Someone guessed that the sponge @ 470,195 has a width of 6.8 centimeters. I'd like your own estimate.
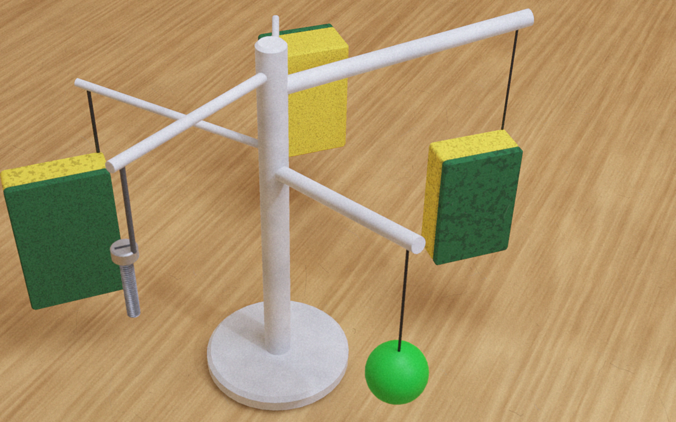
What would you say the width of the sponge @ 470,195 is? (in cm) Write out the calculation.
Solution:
Depth ~ 68.2 cm
Opposite edges: (425, 193), (515, 201)
Apparent size = sqrt((515 - 425)**2 + (201 - 193)**2) = 90 px
Focal length ~ 970 px
Physical size = depth * apparent size / focal length = 68.2 * 90 / 970 = 6.3 cm
